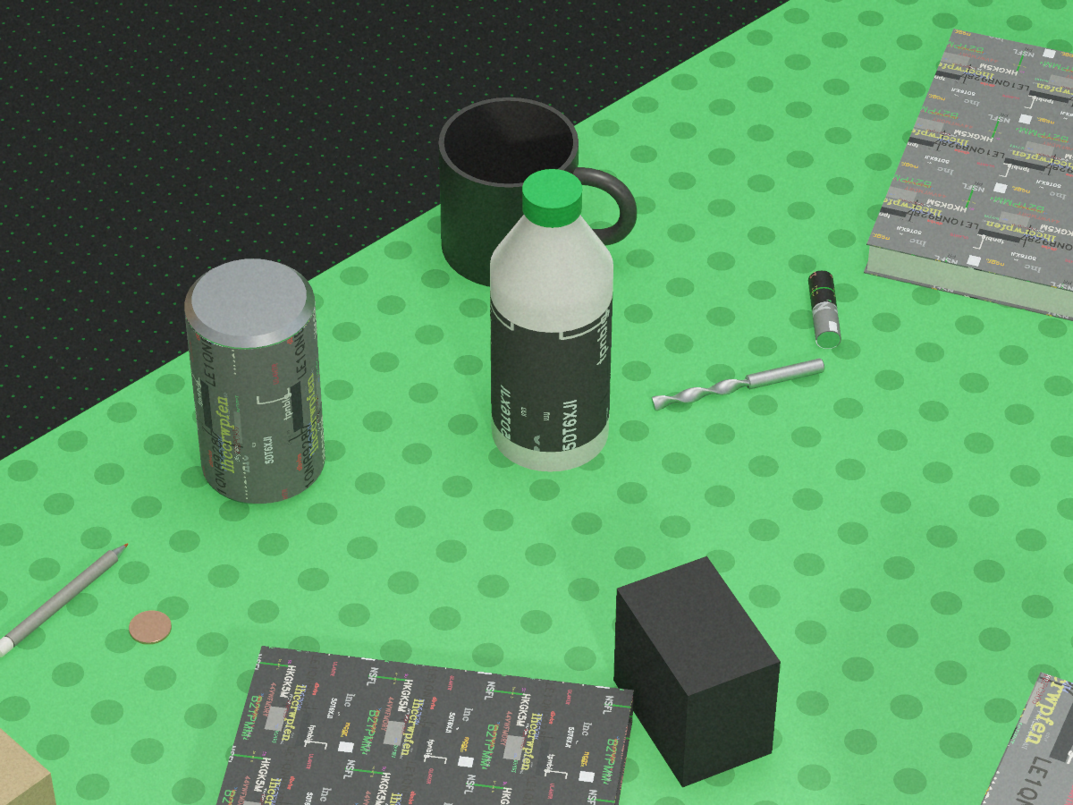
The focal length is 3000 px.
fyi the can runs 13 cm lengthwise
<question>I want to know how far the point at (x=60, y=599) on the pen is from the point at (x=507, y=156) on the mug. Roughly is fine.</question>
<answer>38 cm</answer>
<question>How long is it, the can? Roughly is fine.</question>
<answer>13 cm</answer>
